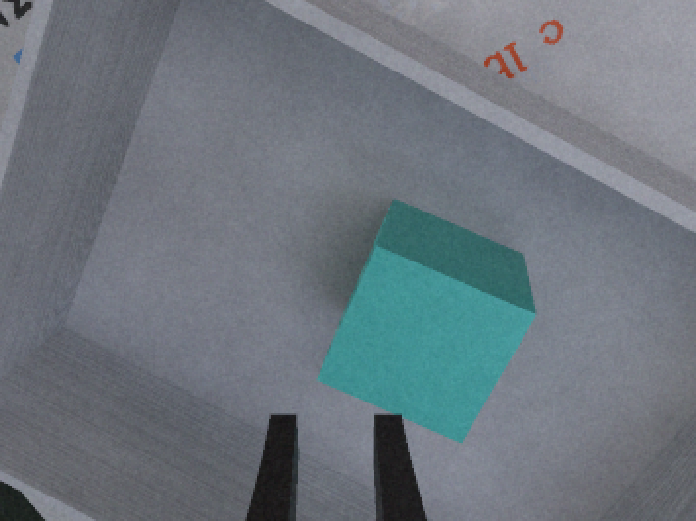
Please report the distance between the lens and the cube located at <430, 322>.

223 millimeters

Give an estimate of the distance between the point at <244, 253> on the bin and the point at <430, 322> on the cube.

96 millimeters

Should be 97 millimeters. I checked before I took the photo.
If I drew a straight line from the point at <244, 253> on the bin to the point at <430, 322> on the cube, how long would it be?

97 millimeters

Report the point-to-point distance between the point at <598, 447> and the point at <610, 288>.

73 millimeters

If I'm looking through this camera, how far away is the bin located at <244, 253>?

288 millimeters

